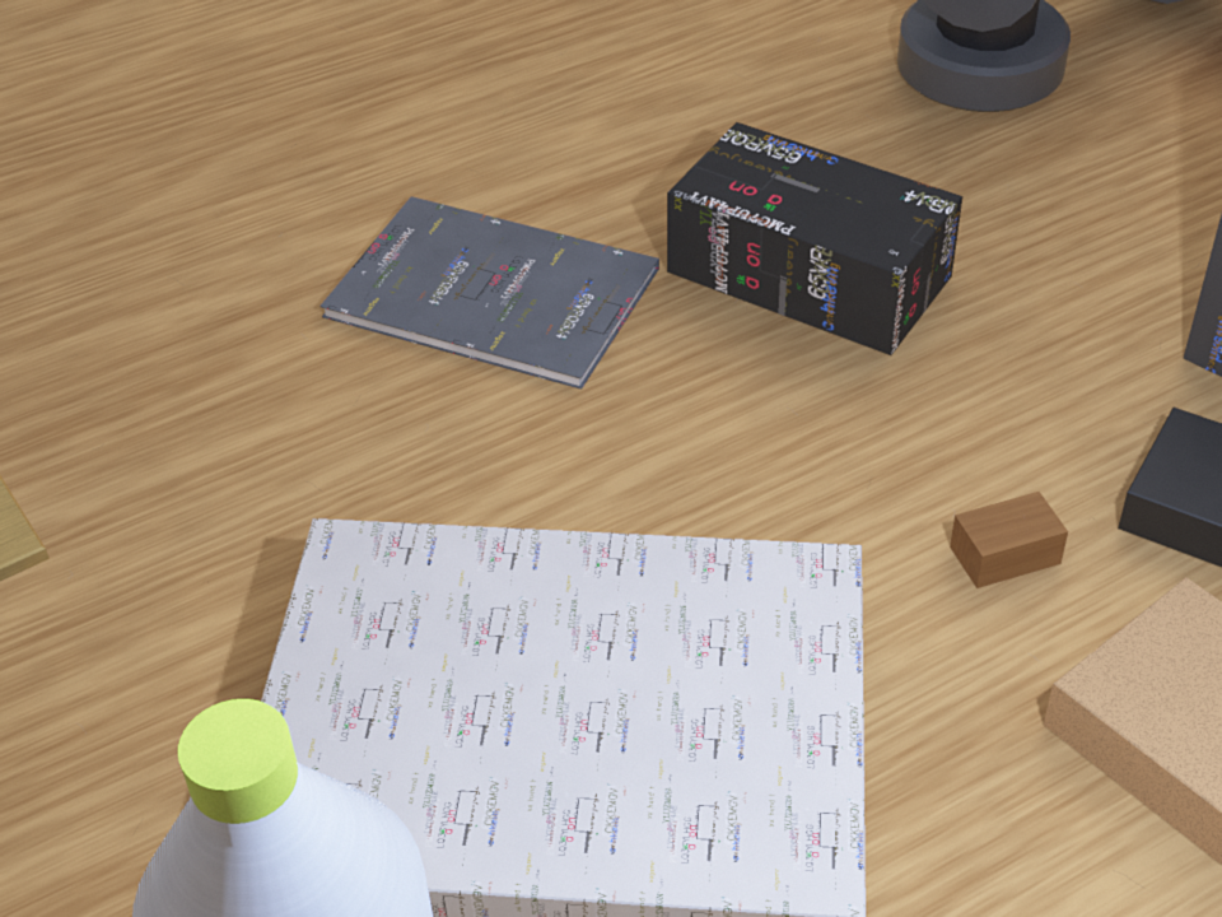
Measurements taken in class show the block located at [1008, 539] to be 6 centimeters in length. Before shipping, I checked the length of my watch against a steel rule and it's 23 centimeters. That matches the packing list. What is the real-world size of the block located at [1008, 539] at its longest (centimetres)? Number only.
6
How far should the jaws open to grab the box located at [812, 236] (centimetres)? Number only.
11
